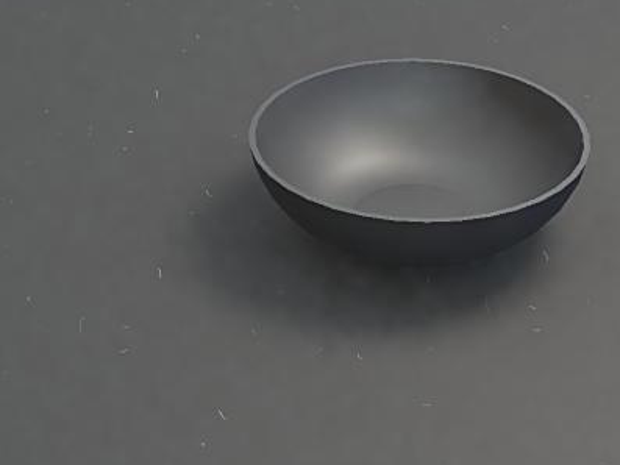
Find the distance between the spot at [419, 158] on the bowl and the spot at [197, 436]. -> 0.242 metres
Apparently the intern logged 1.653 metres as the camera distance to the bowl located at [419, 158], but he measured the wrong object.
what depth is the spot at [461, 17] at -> 1.092 metres
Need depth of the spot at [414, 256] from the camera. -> 0.81 metres
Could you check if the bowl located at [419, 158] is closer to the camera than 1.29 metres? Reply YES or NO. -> YES
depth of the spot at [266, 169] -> 0.829 metres
